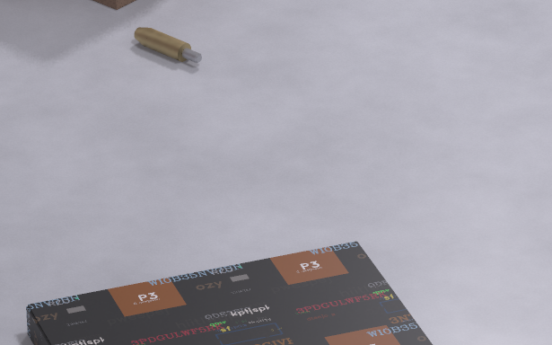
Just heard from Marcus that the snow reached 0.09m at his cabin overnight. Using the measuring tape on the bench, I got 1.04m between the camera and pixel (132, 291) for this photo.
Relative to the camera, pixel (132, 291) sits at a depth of 1.04m.
